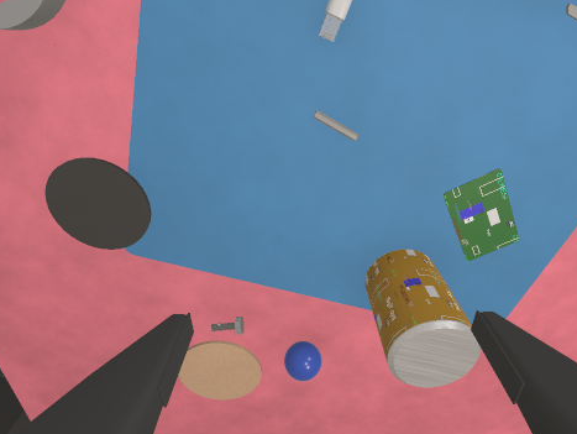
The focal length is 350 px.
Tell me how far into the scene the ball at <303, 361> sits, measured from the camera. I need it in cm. 37.1
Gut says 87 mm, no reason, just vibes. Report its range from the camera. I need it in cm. 37.1
